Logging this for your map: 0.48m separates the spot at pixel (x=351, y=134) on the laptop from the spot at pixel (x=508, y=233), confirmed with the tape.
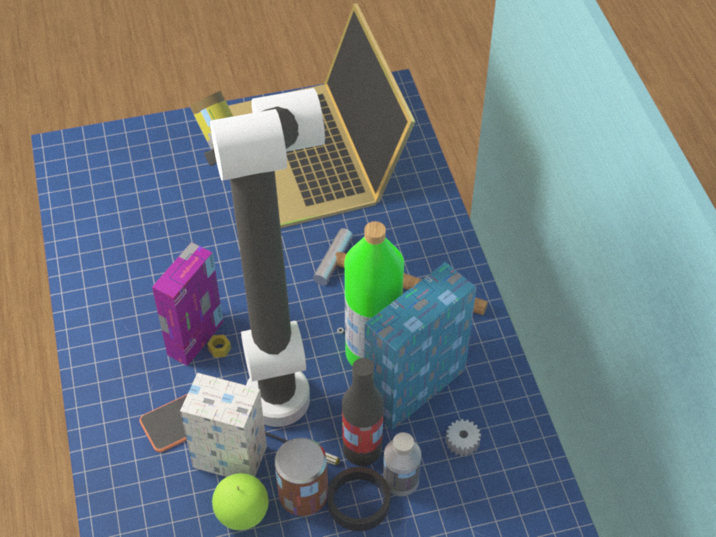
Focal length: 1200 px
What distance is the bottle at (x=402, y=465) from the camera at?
1.72m
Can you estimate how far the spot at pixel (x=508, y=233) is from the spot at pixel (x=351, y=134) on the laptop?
0.48m
